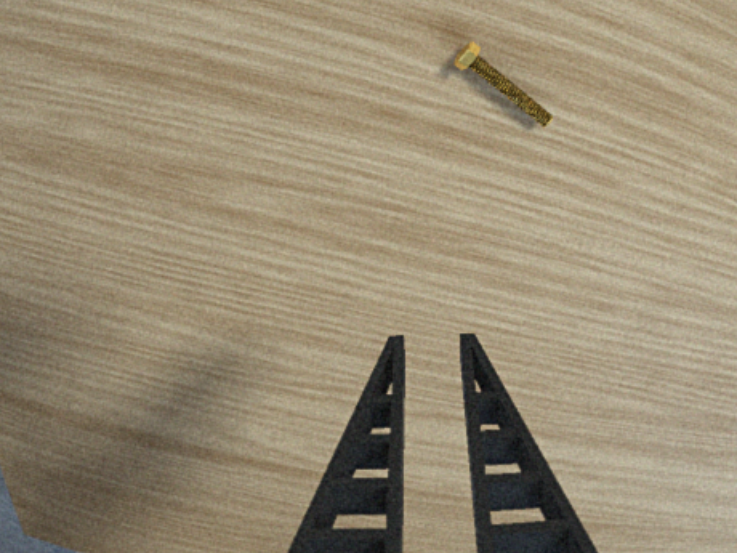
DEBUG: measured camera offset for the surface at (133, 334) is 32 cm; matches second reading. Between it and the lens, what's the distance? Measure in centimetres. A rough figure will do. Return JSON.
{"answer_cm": 32}
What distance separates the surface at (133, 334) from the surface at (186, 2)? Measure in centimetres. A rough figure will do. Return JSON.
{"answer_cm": 18}
